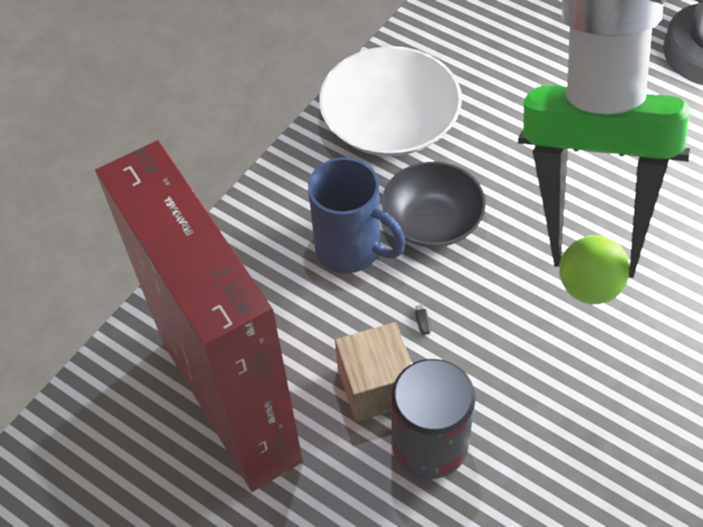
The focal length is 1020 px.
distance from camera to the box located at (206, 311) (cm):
73.9
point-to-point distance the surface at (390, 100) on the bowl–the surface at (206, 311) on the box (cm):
55.6
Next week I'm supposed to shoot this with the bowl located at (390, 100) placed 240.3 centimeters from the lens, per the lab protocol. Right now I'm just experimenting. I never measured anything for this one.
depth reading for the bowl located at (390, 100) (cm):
122.3
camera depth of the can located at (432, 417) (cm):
88.1
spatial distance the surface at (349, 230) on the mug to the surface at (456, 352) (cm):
16.6
